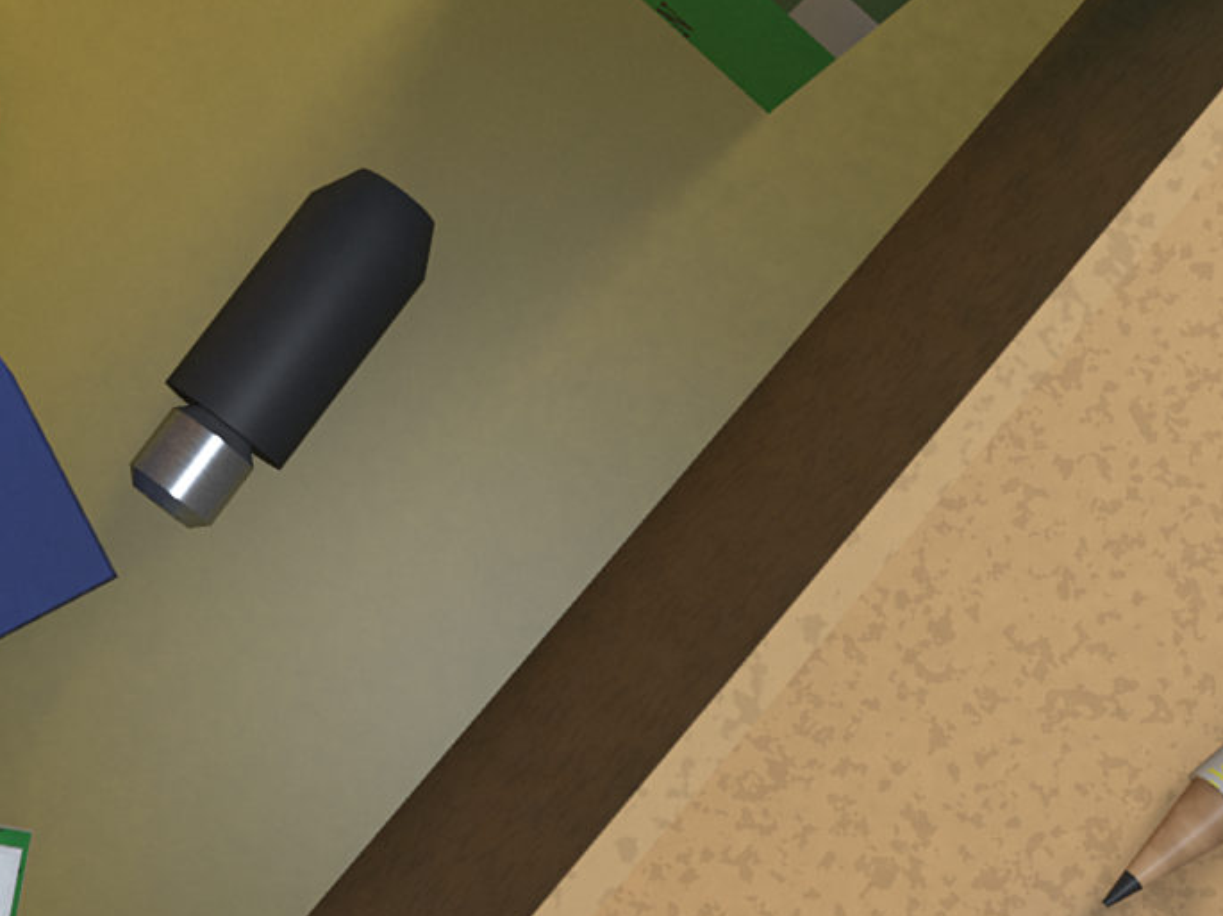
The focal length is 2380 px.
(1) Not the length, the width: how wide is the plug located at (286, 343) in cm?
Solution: Around 1.9cm.
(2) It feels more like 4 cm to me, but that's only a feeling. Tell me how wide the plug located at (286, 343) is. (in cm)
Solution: Around 1.9cm.
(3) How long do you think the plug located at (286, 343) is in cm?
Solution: Around 5.4cm.
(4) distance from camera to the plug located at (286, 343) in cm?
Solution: Around 32cm.
